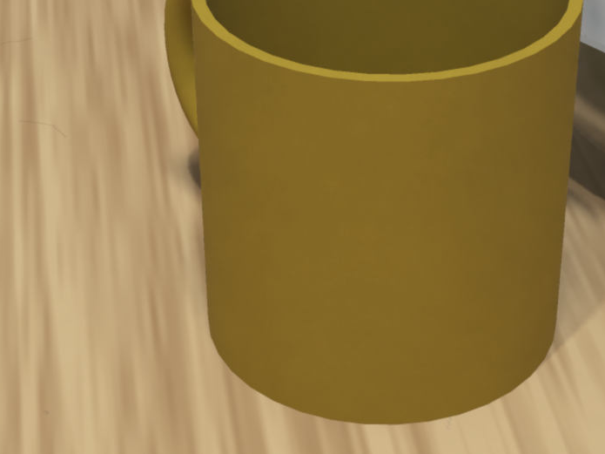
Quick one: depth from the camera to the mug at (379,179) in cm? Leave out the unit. 36.5
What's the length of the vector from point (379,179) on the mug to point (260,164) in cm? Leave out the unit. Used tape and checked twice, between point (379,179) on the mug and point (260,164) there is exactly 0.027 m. 2.7
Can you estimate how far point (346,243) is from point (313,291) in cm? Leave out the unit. 1.6
